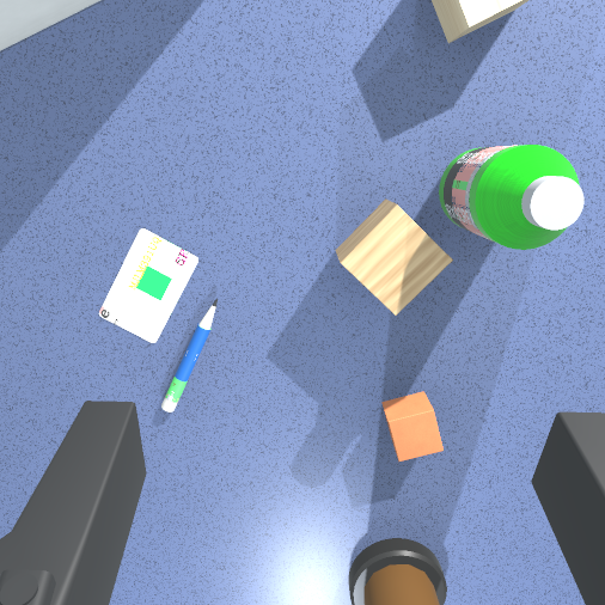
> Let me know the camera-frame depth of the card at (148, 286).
around 0.469 m
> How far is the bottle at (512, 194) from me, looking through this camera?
around 0.335 m
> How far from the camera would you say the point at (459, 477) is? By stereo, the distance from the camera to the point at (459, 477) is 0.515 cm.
I think there's been a mix-up: it looks like 0.515 m, not 0.515 cm.
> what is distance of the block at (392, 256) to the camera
around 0.405 m
